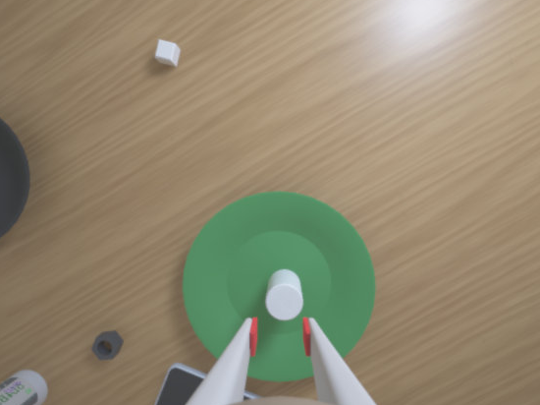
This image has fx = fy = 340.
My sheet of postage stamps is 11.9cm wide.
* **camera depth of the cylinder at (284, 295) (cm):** 30.6
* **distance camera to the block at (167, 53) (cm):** 34.2
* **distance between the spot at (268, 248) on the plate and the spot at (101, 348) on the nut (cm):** 21.2
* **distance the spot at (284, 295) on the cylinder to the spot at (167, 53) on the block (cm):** 26.1
